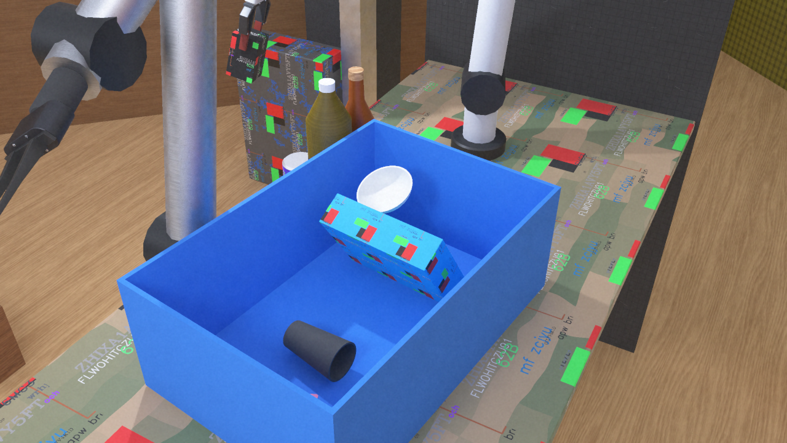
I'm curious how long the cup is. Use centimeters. 12 cm
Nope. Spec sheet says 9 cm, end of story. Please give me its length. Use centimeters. 9 cm
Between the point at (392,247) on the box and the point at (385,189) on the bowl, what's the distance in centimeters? 12 cm
